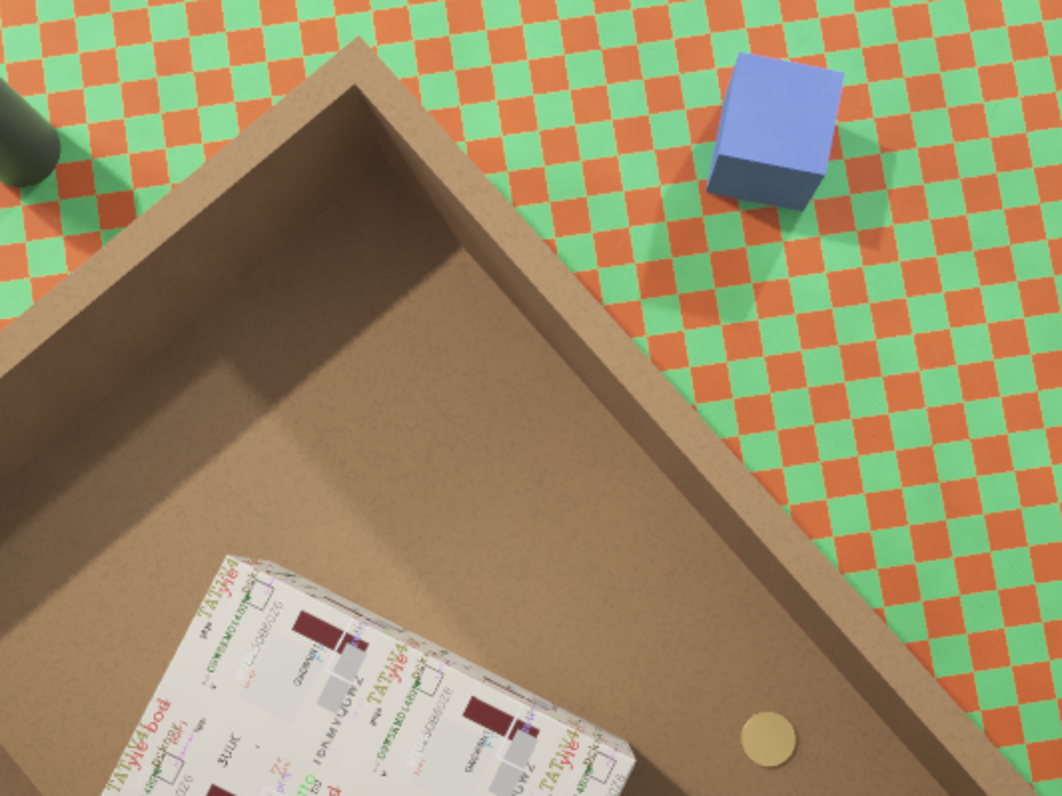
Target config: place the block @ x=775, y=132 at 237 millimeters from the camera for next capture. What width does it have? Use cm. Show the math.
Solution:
Distance from the camera ≈ 45.2 cm
Opposite edges: (721, 121), (829, 143)
Span in pixels = sqrt((829 - 721)^2 + (143 - 121)^2) = 110 px
Focal length ≈ 1170 px
True span = distance from the camera * span in pixels / focal length = 45.2 * 110 / 1170 = 4.2 cm
